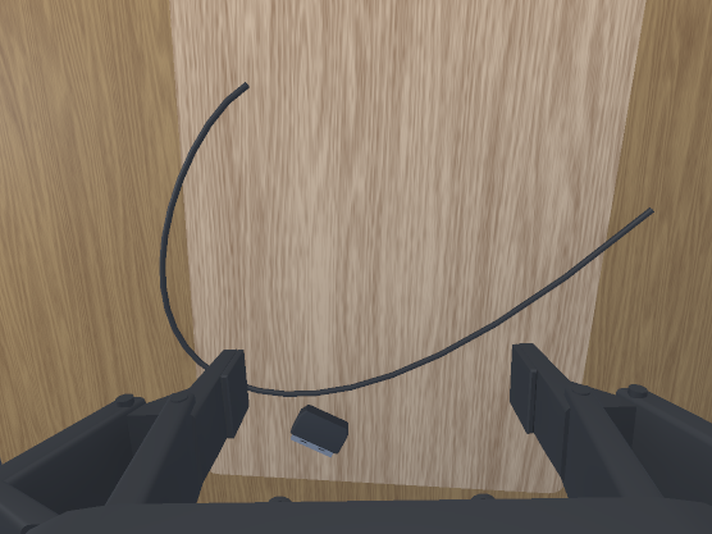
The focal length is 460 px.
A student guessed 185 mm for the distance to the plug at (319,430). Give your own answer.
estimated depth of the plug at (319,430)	339 mm.
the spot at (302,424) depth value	339 mm.
